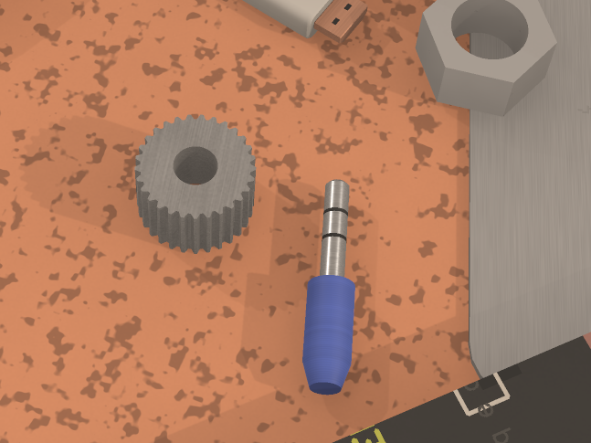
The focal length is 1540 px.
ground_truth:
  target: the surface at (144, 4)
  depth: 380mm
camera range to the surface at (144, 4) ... 380mm
